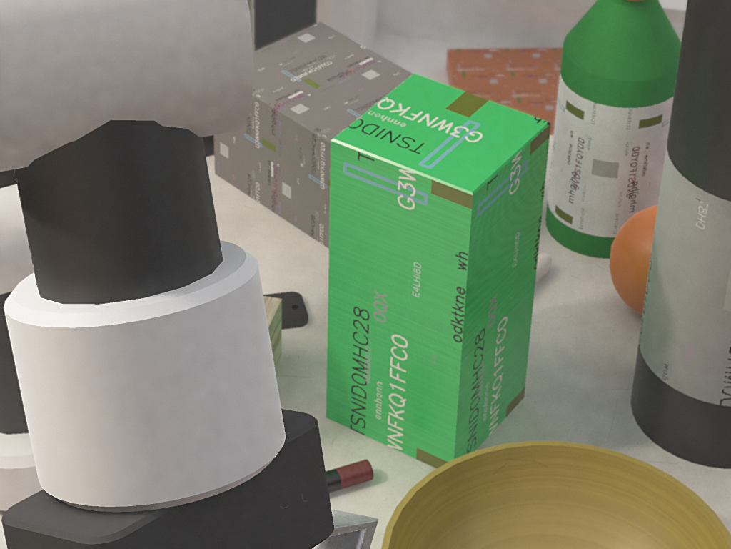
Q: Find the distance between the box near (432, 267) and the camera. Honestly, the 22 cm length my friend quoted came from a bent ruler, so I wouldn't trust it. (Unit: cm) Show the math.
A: Actual span ~ 18.2 cm
Endpoints: (409, 455), (445, 84)
Span in the image = sqrt((445 - 409)**2 + (455 - 84)**2) = 373 px
Focal length ~ 1960 px
Depth = focal length * actual span / span in the image = 1960 * 18.2 / 373 = 95.6 cm
